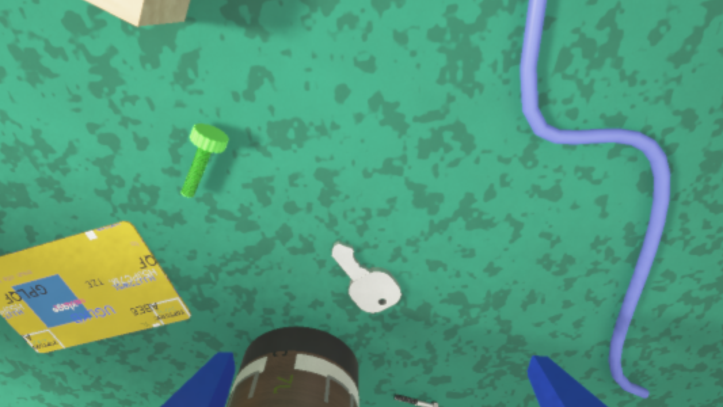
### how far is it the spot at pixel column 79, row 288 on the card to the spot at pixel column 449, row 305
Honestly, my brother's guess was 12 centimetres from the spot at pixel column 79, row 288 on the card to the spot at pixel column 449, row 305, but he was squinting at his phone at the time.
16.6 centimetres

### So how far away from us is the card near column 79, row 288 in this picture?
17.4 centimetres

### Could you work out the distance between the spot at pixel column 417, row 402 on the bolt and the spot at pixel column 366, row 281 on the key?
8.3 centimetres

